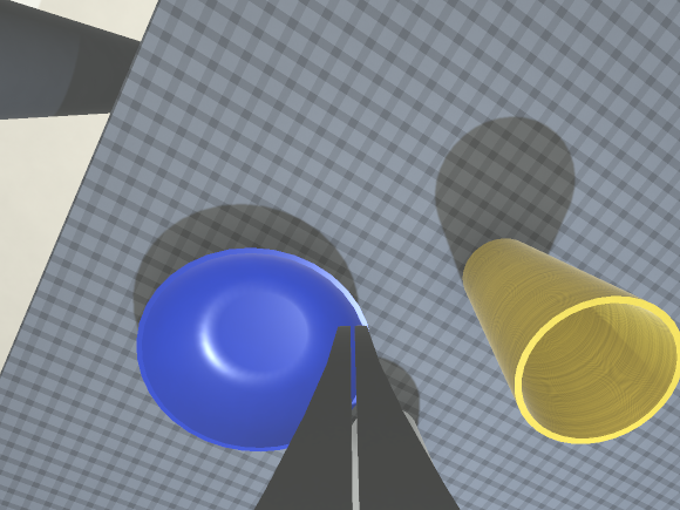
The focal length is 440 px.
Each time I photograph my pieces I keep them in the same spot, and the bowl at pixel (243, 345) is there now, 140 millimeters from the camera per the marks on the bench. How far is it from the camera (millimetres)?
140 millimeters
